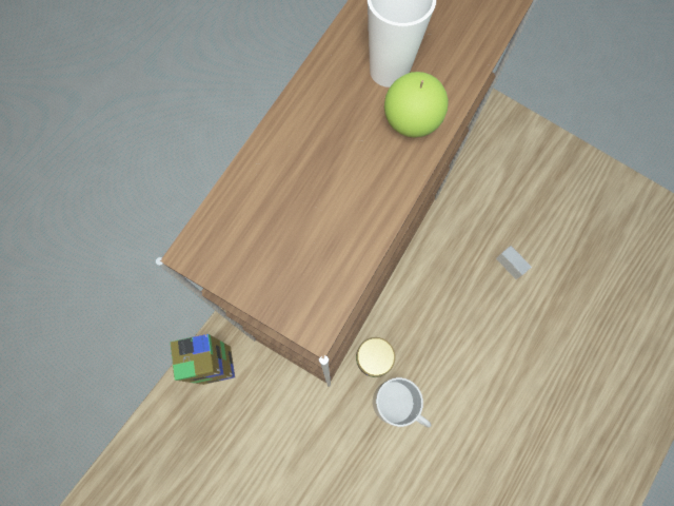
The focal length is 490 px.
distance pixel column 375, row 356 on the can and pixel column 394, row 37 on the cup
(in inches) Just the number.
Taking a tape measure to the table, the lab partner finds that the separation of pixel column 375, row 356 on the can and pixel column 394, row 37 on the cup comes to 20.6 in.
20.6

